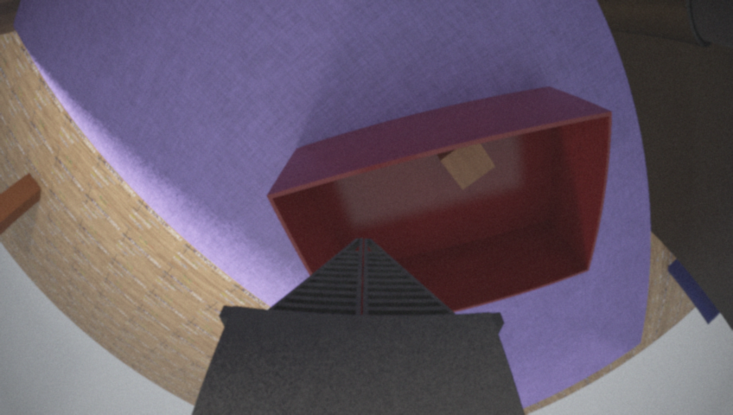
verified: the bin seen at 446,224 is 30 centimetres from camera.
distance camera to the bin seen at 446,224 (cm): 30
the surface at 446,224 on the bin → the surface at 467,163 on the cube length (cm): 9
